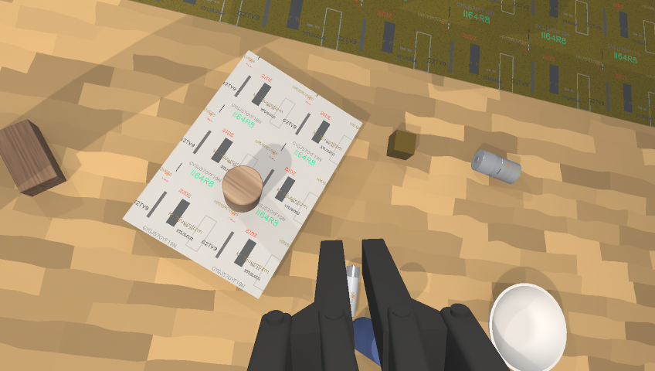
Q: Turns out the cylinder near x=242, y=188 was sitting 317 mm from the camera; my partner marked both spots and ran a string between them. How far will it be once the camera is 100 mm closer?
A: 217 mm
